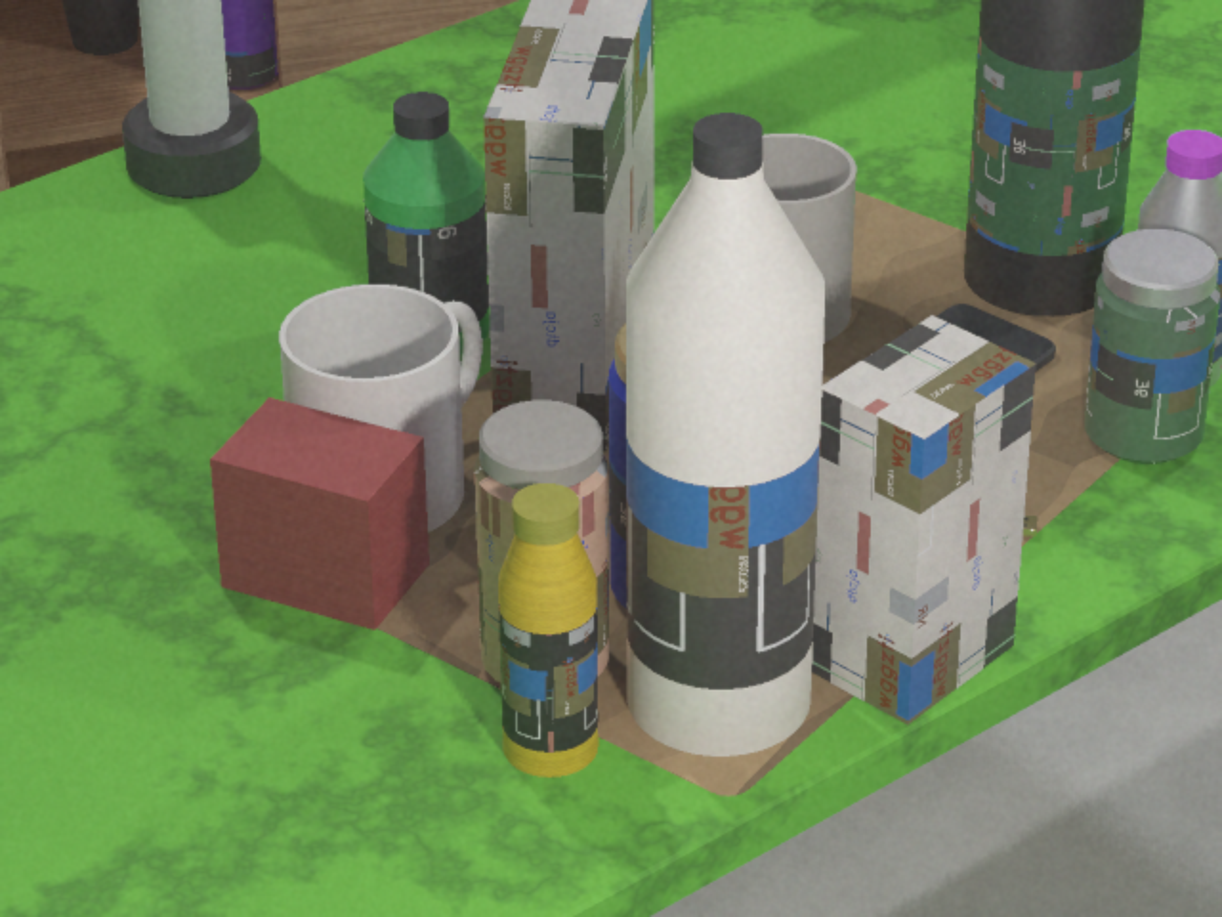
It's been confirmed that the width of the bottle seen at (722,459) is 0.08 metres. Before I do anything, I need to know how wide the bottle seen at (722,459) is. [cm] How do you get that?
True size = 8.0 cm (from the question)
No estimate is needed, so the answer is 8.0 cm.
